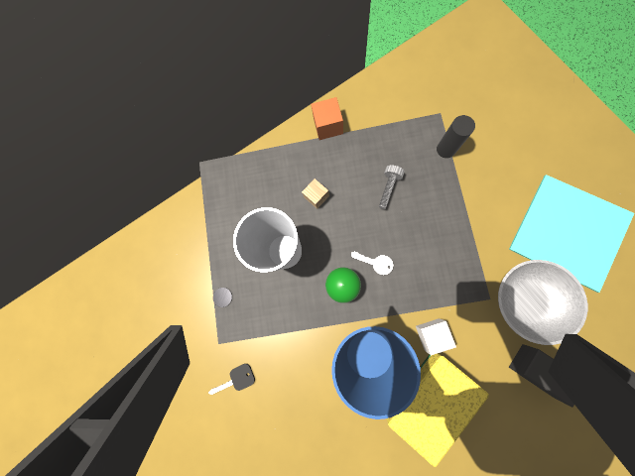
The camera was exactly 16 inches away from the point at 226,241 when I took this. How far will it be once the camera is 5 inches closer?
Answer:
11 inches
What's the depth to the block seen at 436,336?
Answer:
13.2 inches
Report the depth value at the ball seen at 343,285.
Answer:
13.4 inches
